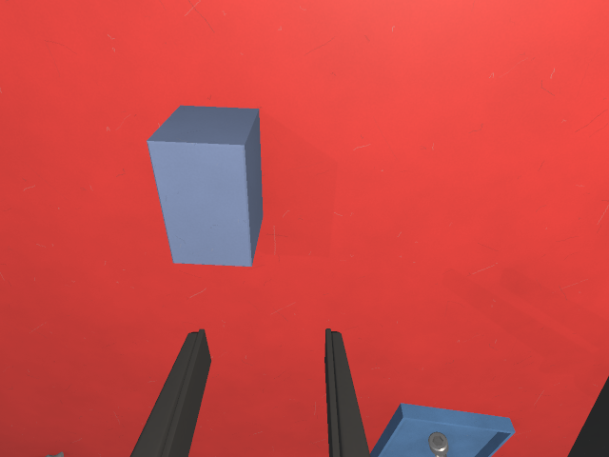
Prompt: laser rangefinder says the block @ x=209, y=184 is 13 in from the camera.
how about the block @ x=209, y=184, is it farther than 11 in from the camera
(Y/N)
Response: Y.

